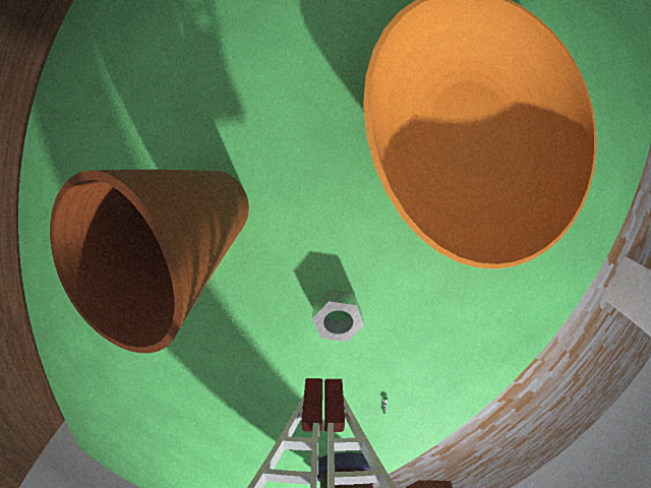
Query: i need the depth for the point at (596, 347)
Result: 1159 millimeters.
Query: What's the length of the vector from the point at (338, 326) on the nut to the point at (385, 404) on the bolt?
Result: 114 millimeters.
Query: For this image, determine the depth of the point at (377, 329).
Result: 202 millimeters.
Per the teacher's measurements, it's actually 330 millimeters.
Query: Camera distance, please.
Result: 330 millimeters.
